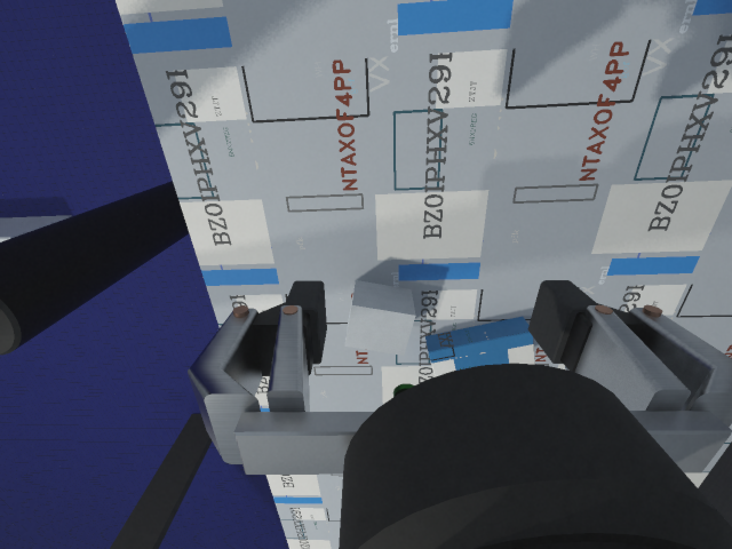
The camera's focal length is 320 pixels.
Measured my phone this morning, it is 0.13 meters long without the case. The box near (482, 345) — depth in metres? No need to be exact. ~0.27 meters.
